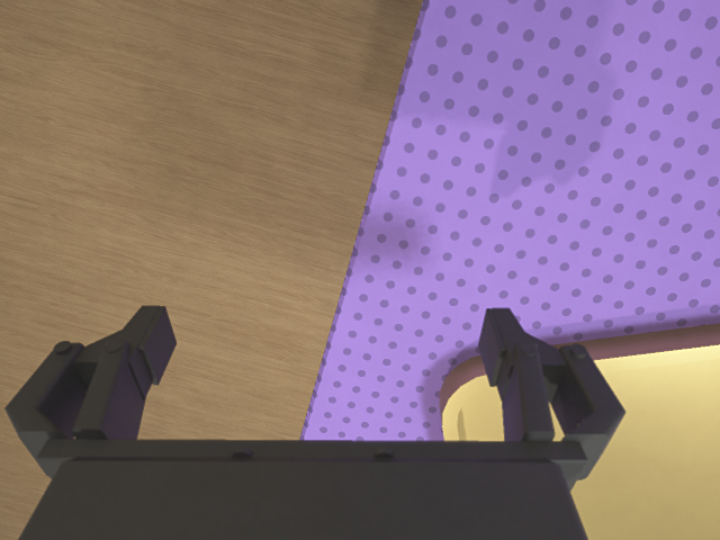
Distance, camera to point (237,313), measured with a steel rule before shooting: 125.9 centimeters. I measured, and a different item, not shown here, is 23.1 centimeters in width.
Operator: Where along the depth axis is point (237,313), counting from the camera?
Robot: 125.9 centimeters
